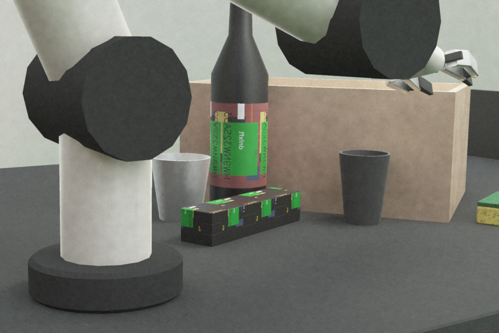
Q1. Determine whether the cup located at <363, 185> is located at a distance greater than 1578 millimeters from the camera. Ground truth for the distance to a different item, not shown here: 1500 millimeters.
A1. no

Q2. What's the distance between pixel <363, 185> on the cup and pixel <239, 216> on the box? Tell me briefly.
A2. The distance from pixel <363, 185> on the cup to pixel <239, 216> on the box is 177 millimeters.

